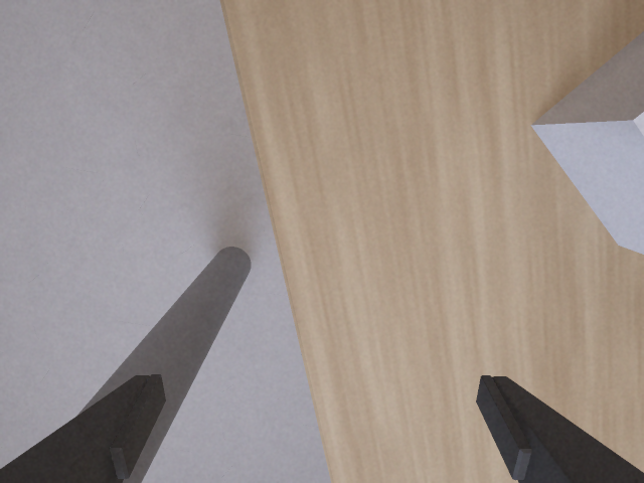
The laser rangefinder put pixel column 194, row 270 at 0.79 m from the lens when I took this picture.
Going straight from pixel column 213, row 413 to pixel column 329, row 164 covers 0.856 m.
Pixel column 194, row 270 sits 0.79 m from the camera.
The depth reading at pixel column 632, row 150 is 0.109 m.
